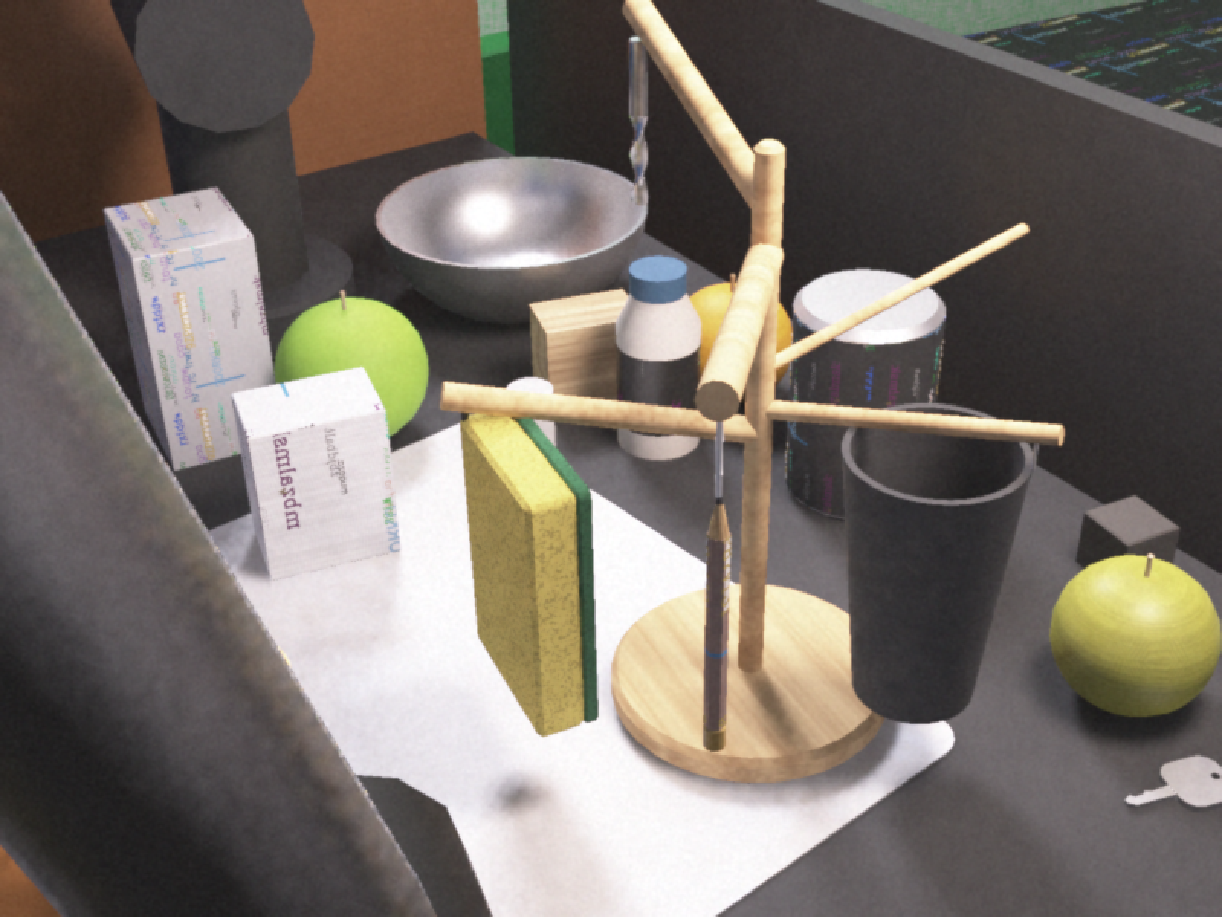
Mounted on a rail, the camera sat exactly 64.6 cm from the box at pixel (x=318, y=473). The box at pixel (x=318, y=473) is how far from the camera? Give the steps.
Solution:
Distance = 64.6 cm, as given
Answer: 64.6 cm
